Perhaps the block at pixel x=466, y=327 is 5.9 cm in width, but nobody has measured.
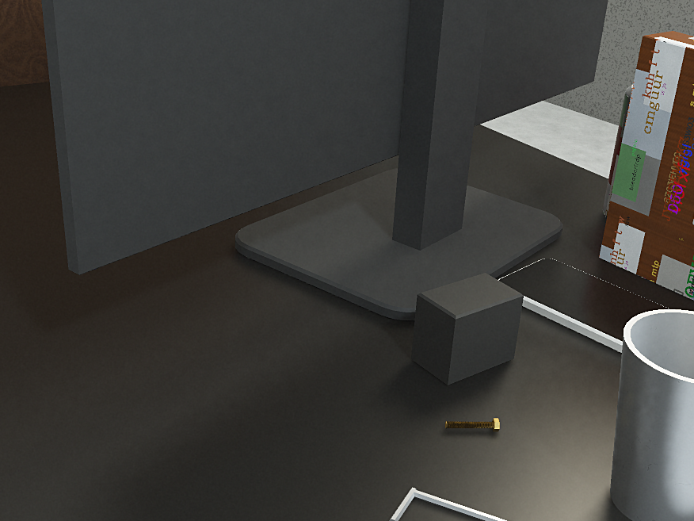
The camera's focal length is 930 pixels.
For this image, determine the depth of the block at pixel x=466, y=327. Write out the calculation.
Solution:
Real span ~ 6.6 cm
Opposite edges: (412, 345), (520, 312)
Span in pixels = sqrt((520 - 412)**2 + (345 - 312)**2) = 113 px
Depth = focal length * real span / span in pixels = 930 * 6.6 / 113 = 54.3 cm
